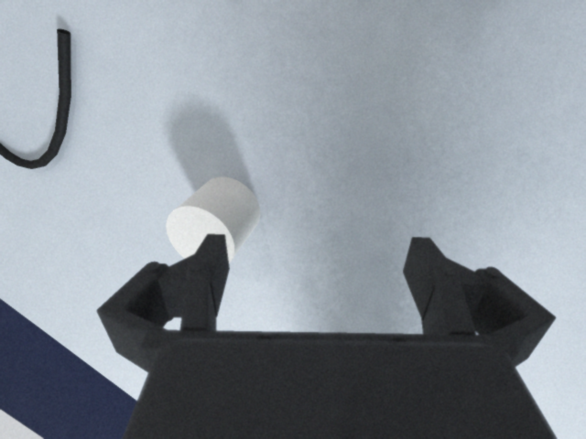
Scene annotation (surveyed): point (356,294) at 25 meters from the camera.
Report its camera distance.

About 0.237 meters, going by the photo. Is 25 meters a typo?

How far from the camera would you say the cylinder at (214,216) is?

0.184 meters

